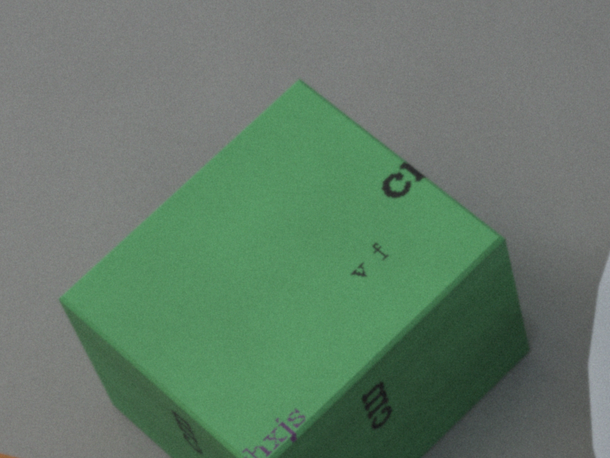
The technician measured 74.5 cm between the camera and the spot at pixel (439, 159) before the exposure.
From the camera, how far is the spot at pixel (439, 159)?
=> It's 74.5 cm, as stated.
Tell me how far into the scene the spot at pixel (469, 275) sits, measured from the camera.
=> 65.7 cm.
